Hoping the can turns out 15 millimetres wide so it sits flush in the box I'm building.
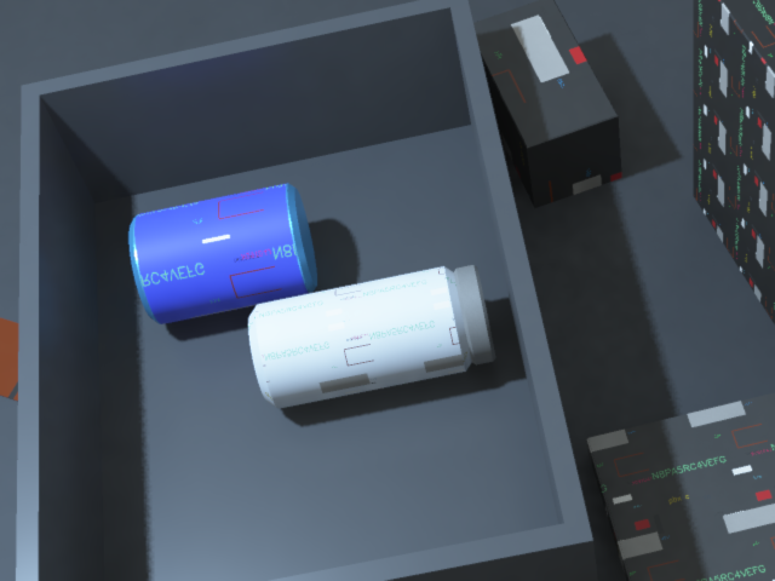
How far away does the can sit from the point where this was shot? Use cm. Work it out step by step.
Physical size ≈ 7.2 cm
Opposite edges: (211, 200), (233, 309)
Size in the image = √((233 − 211)² + (309 − 200)²) = 111 px
Focal length ≈ 1550 px
Depth = focal length × physical size ÷ size in the image = 1550 × 7.2 ÷ 111 = 100.5 cm
